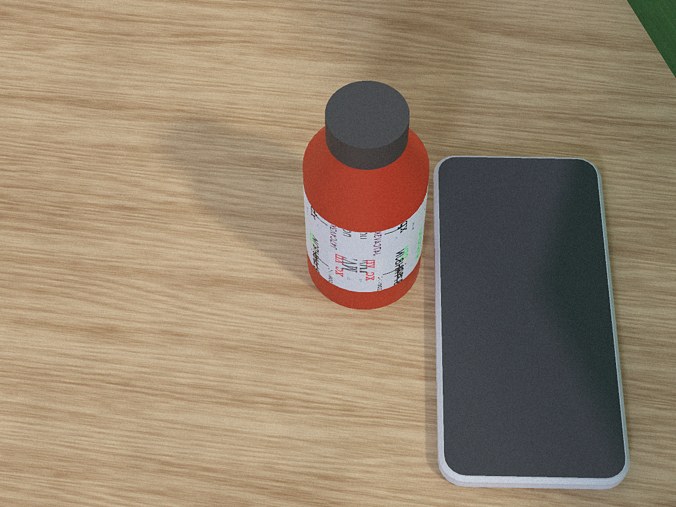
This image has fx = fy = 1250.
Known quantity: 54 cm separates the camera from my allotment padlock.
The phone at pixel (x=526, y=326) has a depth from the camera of 50.3 cm.
